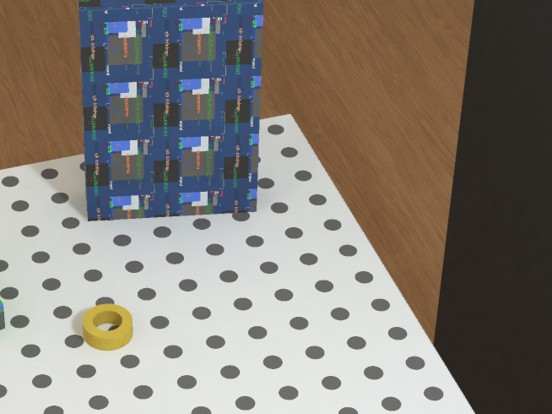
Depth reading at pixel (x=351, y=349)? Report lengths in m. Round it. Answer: 2 m
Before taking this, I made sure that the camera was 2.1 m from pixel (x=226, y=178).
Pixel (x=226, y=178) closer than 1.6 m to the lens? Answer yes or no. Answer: no
